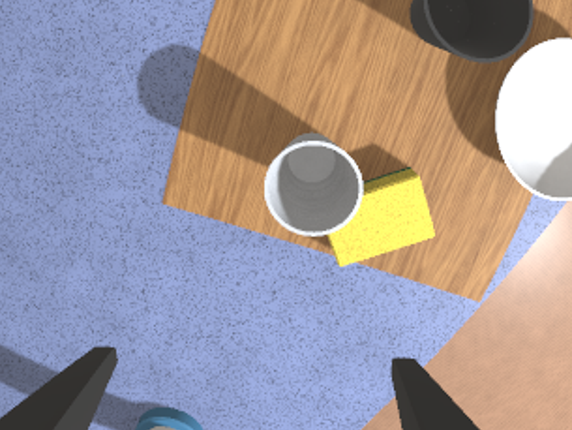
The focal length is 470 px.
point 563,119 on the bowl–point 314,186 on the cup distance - 253 mm
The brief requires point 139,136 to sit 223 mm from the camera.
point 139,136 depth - 426 mm
